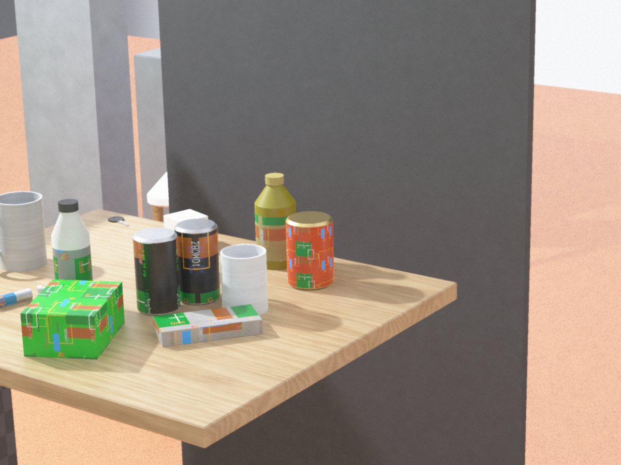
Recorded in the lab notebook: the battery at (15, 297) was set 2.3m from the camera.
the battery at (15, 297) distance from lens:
2.3m
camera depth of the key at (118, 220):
2.7m
